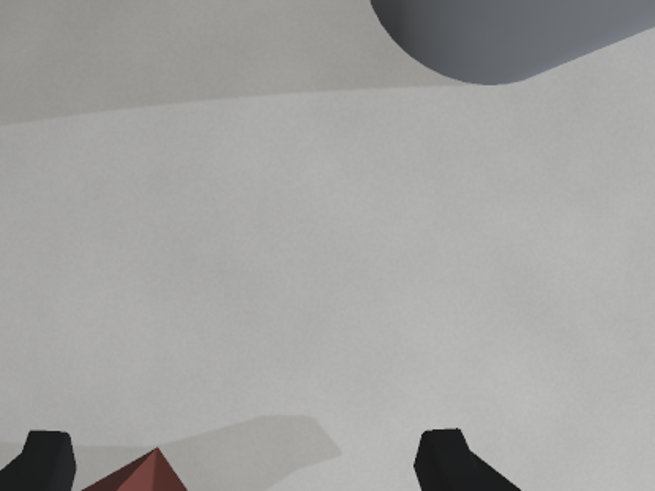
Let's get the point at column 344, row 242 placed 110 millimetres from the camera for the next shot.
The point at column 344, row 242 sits 125 millimetres from the camera.
